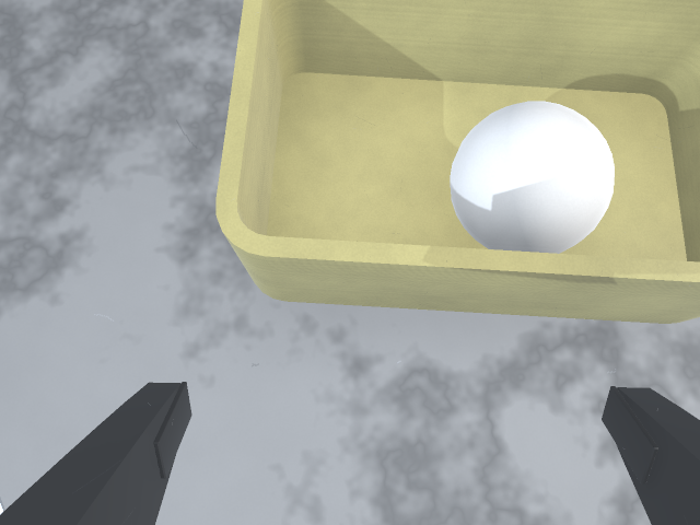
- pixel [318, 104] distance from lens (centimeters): 26.9
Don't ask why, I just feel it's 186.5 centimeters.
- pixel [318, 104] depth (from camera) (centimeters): 26.9
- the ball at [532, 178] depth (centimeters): 19.1
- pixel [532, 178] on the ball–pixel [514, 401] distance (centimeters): 10.3
